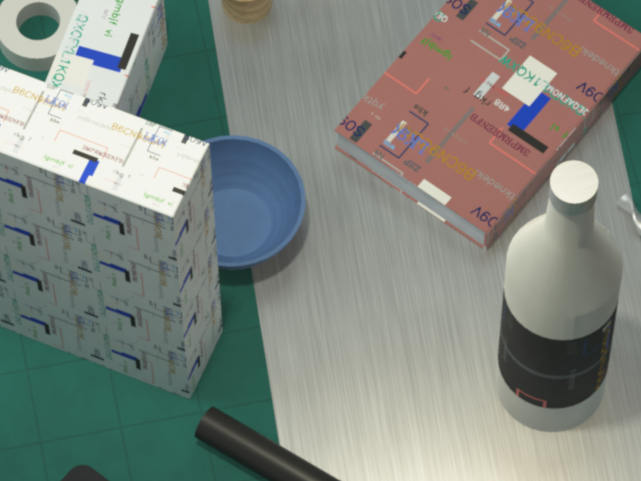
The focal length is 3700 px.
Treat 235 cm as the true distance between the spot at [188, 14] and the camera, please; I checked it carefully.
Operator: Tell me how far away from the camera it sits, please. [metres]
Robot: 2.35 m
